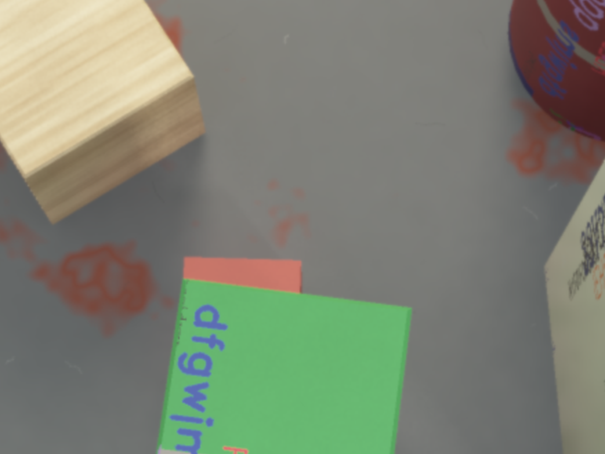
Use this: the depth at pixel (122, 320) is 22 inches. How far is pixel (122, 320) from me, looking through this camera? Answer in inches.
The depth is 22 inches.
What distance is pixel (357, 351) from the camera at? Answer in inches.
14.1 inches.
